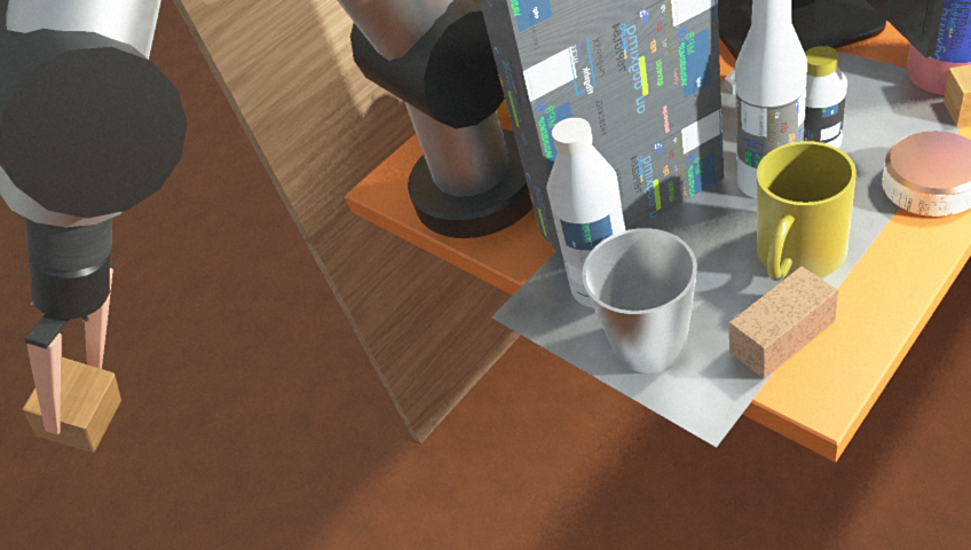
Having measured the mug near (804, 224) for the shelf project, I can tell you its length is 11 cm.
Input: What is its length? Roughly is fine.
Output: 11 cm.
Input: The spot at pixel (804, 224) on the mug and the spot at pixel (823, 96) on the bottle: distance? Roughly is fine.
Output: I get 17 cm.
